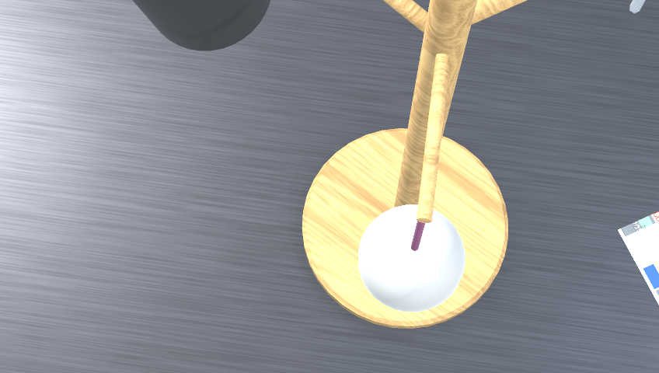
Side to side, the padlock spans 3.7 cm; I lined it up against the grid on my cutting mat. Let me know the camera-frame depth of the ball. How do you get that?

Actual size ≈ 5.5 cm
Opposite edges: (358, 258), (465, 258)
Size in pixels = 465 - 358 = 107 px
Focal length ≈ 1160 px
Depth = focal length * actual size / size in pixels = 1160 * 5.5 / 107 = 59.6 cm
